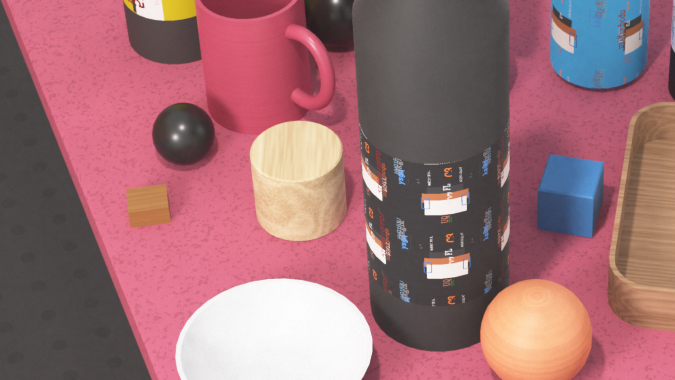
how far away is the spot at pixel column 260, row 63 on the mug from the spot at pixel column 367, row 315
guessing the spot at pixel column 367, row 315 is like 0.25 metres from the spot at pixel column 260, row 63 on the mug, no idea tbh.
0.2 metres
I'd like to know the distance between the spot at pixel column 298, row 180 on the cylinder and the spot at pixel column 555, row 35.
0.24 metres
